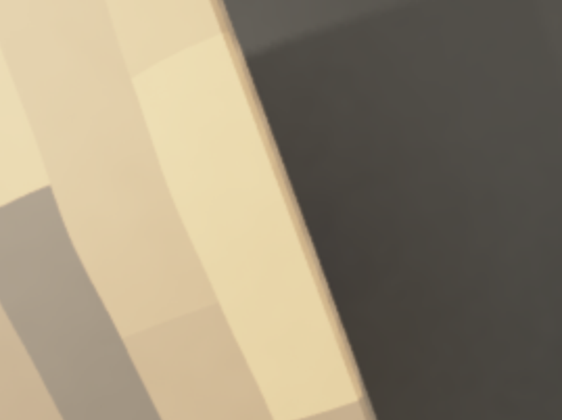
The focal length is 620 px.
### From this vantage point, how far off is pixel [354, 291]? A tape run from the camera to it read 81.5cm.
81.5cm.

